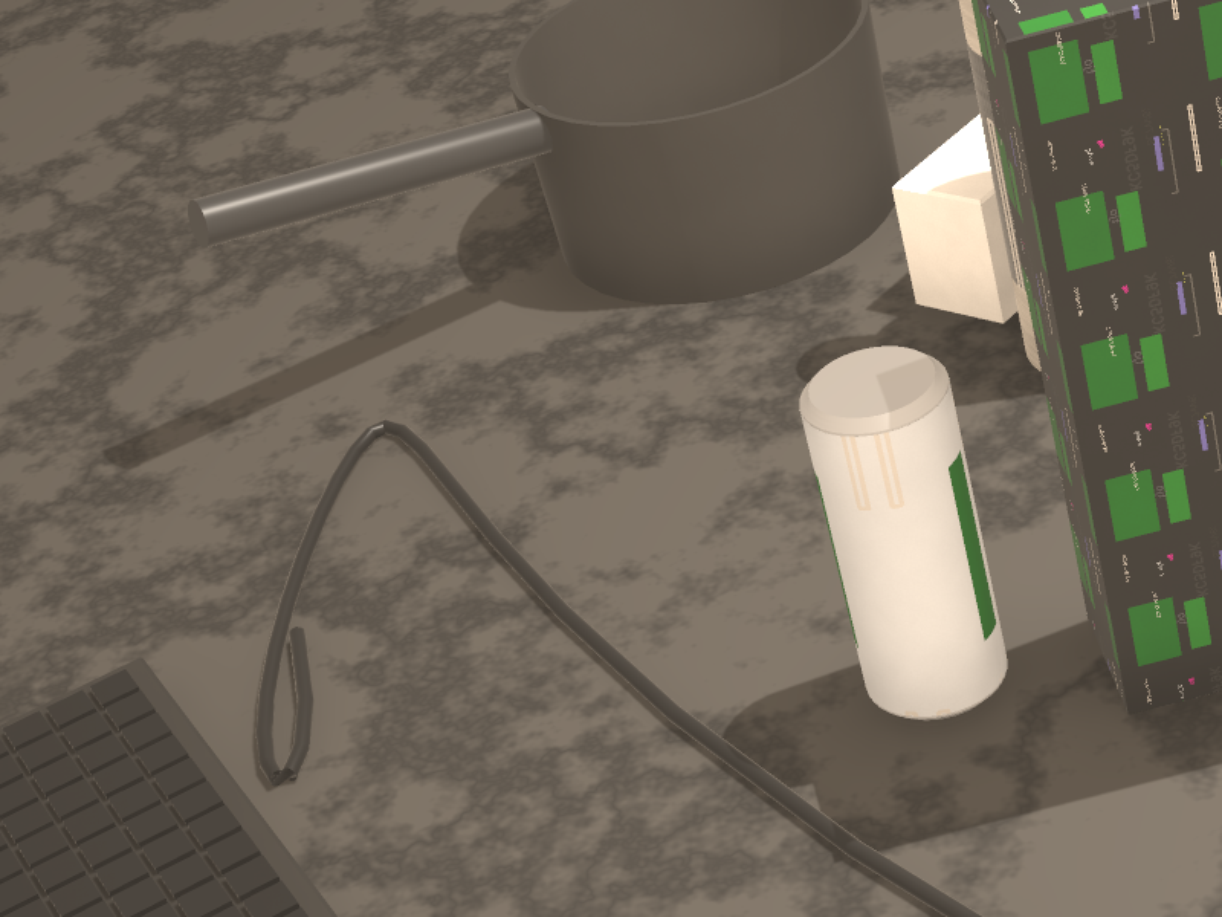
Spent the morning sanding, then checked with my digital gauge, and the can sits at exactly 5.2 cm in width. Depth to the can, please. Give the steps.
Real size: about 5.2 cm (as stated)
Endpoints: (833, 548), (976, 518)
Apparent size = sqrt((976 - 833)^2 + (548 - 518)^2) = 146 px
Focal length: about 3190 px
Depth = focal length * real size / apparent size = 3190 * 5.2 / 146 = 113.6 cm
